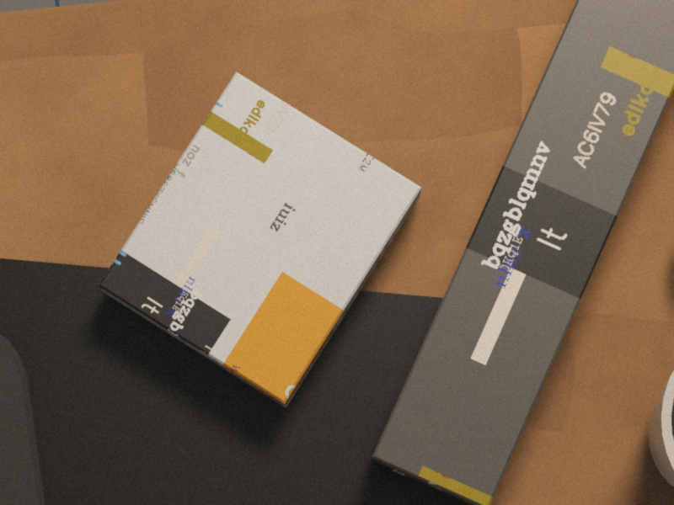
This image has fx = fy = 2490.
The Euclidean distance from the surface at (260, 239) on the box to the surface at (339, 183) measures 3.3 centimetres.
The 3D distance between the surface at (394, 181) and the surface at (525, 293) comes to 6 centimetres.
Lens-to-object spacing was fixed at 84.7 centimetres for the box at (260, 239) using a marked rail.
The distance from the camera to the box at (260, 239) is 84.7 centimetres.
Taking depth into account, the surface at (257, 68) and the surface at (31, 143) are 8.4 centimetres apart.
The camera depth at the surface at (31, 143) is 88.1 centimetres.
